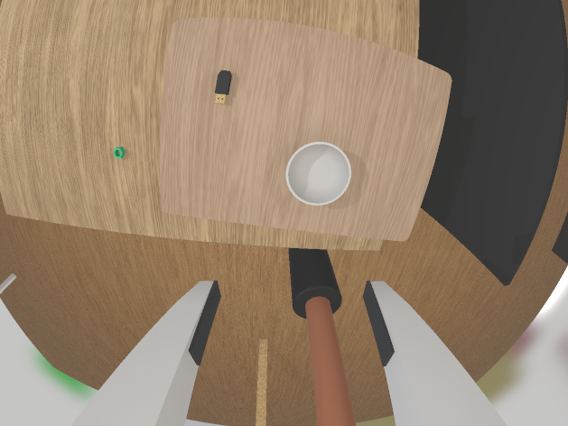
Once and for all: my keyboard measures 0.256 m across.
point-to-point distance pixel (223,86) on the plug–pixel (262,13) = 0.111 m
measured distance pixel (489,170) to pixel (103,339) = 3.013 m
